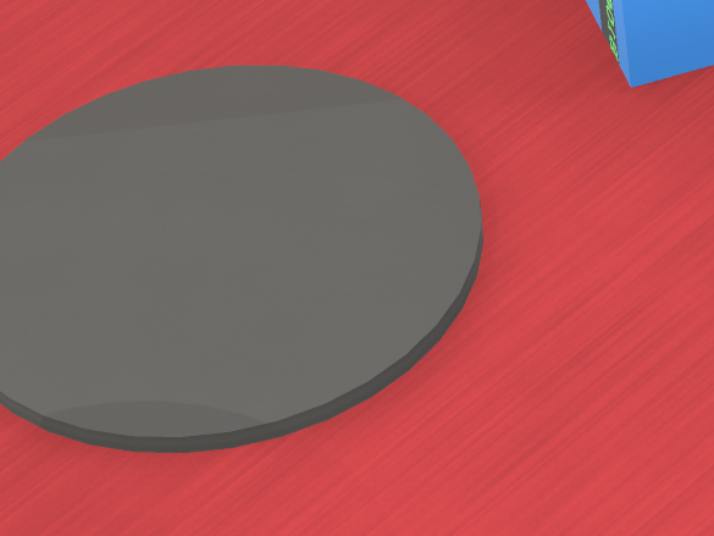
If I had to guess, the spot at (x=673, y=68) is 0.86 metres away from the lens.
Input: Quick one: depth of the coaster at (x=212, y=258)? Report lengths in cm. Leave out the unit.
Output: 65.5
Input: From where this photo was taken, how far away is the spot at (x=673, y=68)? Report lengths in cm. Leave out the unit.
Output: 67.9
